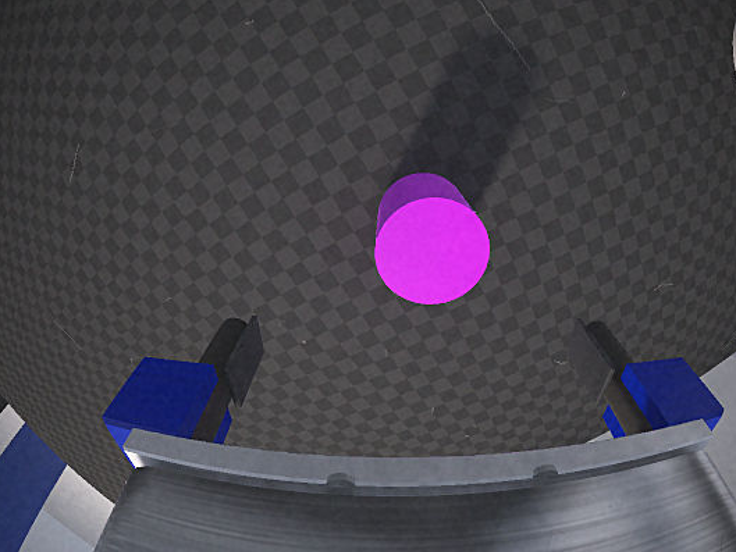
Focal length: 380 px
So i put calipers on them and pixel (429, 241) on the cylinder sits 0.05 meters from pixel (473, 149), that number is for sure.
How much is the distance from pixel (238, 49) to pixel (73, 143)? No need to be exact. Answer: 0.1 meters
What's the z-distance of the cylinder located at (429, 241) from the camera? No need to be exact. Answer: 0.11 meters
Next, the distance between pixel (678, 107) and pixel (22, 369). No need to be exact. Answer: 0.46 meters
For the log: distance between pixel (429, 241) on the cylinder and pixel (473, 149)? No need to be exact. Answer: 0.05 meters
